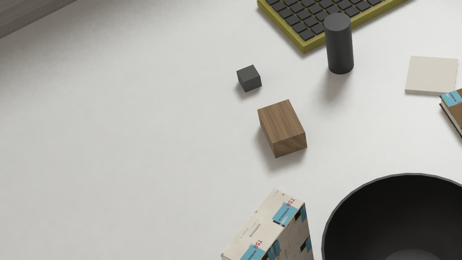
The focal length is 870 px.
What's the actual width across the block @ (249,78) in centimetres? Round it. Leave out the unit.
3
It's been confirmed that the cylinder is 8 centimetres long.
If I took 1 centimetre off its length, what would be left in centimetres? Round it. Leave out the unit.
7
